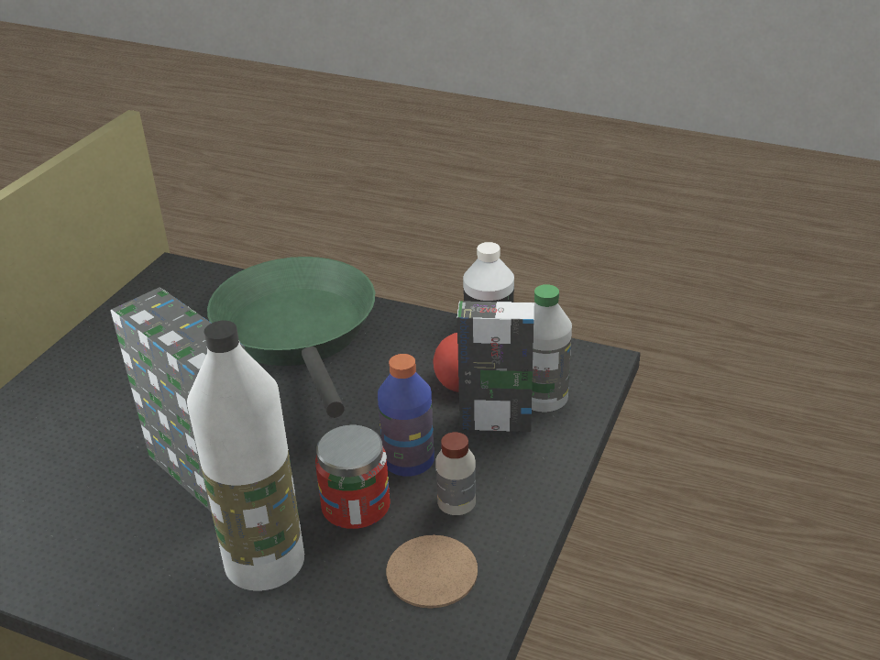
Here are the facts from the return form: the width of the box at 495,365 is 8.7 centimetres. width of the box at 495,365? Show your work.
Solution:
Actual span ≈ 8.7 cm (given)
No estimate is needed, so the answer is 8.7 cm.
